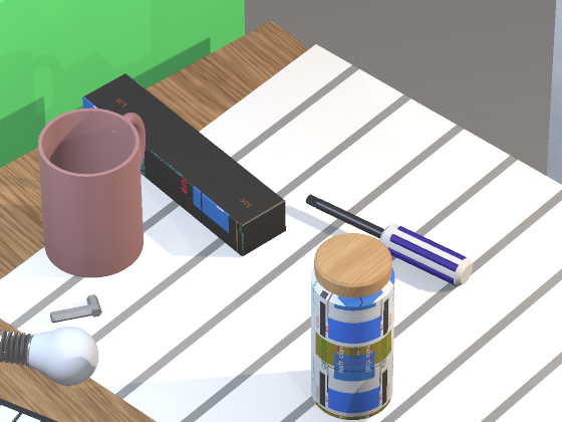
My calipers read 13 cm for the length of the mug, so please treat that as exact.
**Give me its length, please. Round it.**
13 cm

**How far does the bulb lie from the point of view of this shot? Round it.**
275 cm

